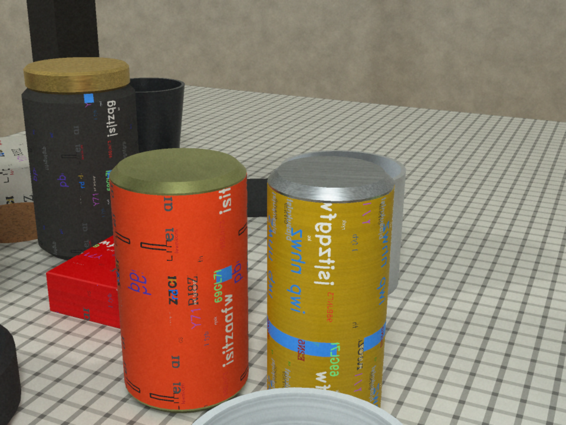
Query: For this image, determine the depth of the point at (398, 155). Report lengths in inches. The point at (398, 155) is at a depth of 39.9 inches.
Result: 39.9 inches
